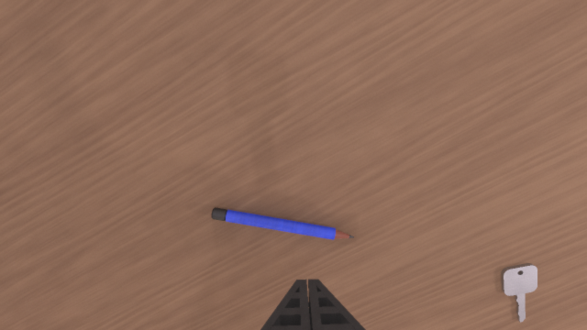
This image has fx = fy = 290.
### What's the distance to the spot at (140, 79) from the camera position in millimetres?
182mm

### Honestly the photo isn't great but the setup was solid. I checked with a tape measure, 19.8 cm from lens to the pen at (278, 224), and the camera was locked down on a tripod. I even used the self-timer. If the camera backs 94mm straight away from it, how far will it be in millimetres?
292mm

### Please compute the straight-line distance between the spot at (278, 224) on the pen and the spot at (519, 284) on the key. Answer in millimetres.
188mm

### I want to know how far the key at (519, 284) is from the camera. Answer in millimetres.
215mm

